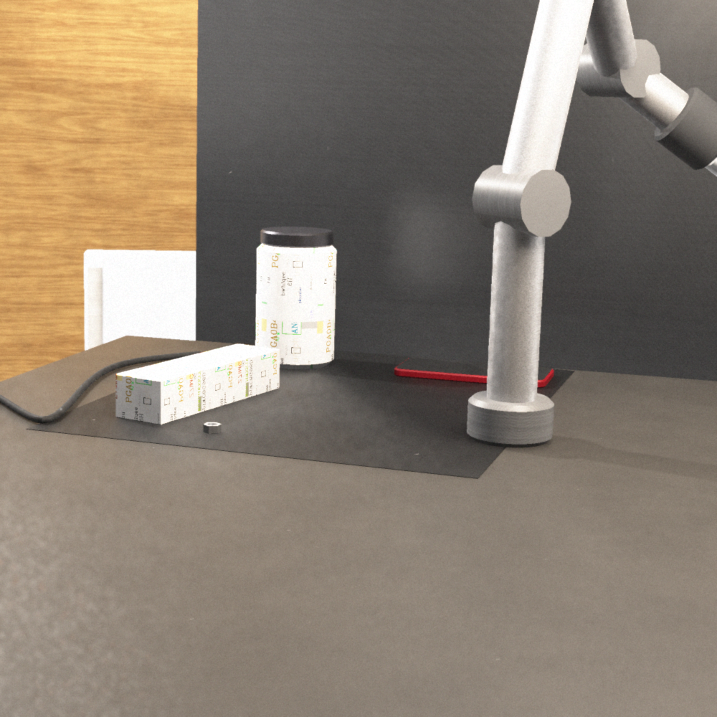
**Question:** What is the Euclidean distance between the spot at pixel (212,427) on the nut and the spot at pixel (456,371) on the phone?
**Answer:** Roughly 340 mm in a straight line.

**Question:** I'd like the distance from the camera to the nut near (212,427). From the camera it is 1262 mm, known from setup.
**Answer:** No need to estimate: it's 1262 mm.

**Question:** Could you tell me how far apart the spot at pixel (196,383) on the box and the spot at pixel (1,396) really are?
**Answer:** 192 mm

